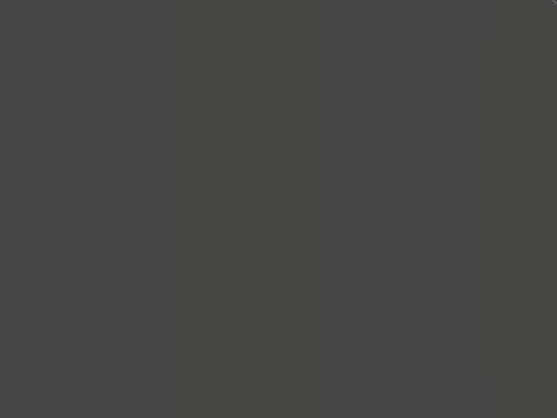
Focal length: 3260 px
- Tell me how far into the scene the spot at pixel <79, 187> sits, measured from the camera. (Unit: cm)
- 103 centimeters
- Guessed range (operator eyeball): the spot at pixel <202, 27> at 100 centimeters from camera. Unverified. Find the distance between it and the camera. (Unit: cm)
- 97 centimeters
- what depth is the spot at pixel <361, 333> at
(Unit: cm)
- 90 centimeters
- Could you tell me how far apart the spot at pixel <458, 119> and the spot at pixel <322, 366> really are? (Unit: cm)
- 9 centimeters
